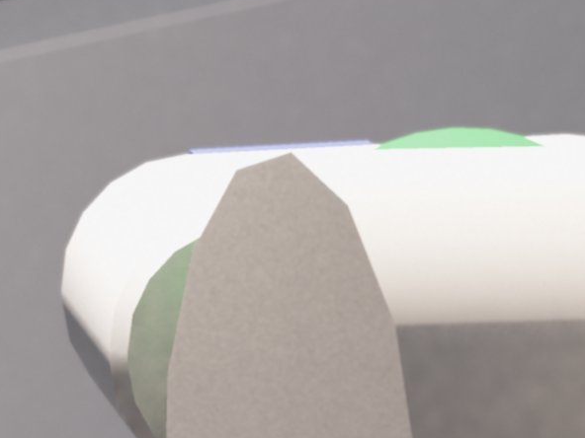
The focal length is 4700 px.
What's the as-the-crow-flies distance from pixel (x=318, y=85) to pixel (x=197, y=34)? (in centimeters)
9.5 centimetres
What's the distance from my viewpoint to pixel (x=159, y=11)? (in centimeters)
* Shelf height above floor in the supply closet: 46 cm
202.2 centimetres
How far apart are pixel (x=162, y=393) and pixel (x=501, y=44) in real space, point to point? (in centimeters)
144.1 centimetres
